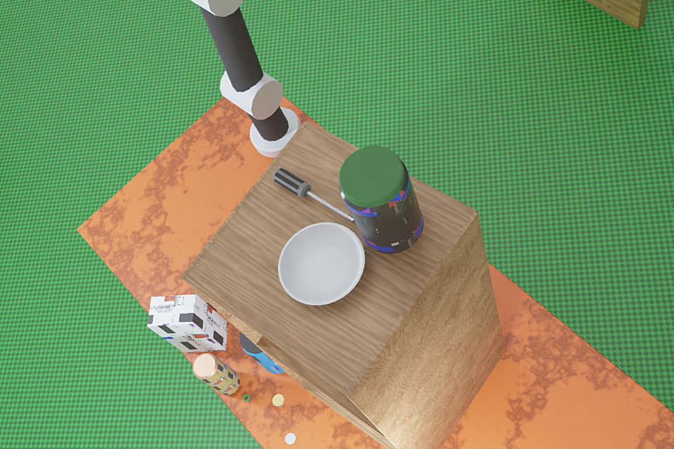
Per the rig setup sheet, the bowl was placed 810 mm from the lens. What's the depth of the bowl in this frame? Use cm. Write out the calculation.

Depth ~ 81.0 cm, as given
No estimate is needed, so the answer is 81.0 cm.
